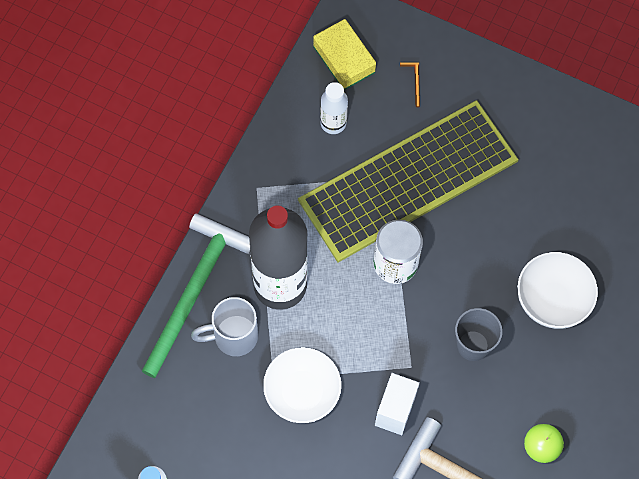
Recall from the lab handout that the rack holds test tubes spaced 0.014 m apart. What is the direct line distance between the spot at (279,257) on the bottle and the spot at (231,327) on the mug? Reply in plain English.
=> I get 0.25 m.
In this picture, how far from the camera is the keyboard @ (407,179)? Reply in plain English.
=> Roughly 2.51 m from the viewpoint.
